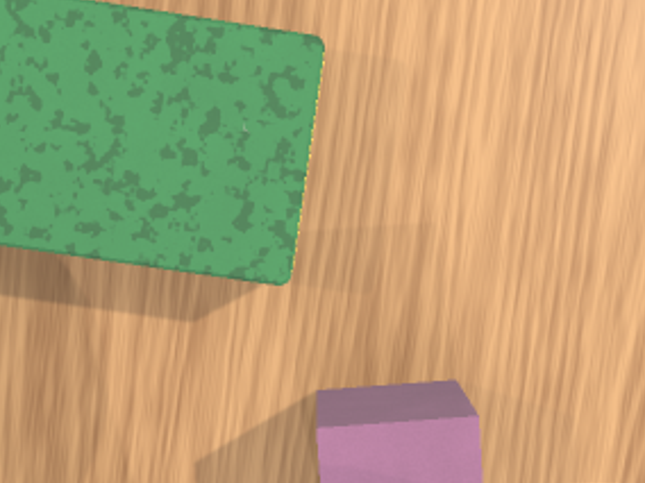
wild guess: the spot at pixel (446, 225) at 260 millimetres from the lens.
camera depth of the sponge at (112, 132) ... 251 millimetres
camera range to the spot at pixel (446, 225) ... 285 millimetres
